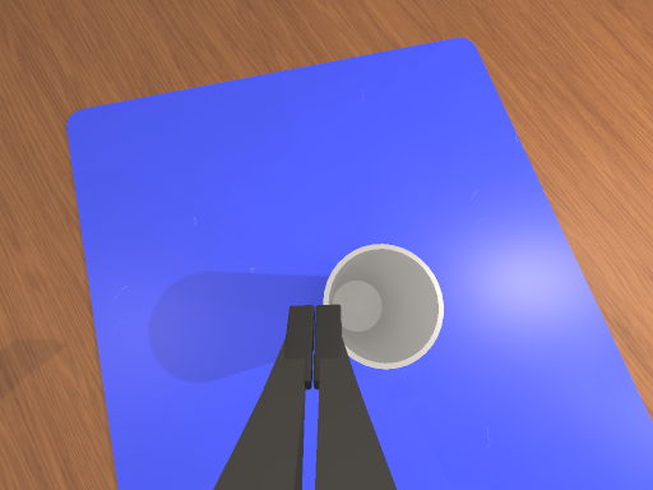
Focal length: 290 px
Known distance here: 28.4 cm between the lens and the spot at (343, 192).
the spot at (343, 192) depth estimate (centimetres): 28.4
